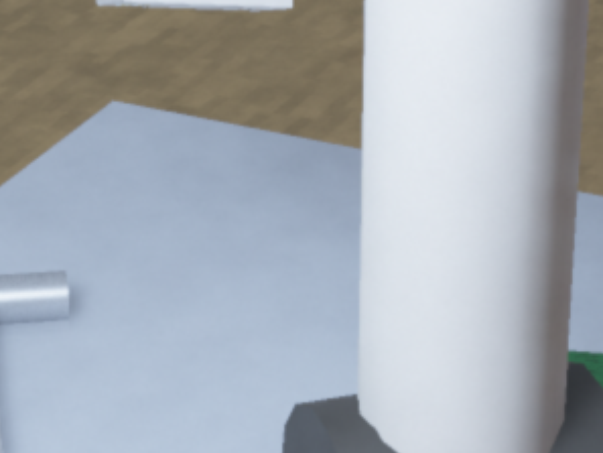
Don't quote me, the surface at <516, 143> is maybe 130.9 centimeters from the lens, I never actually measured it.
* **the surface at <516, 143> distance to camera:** 97.3 centimeters
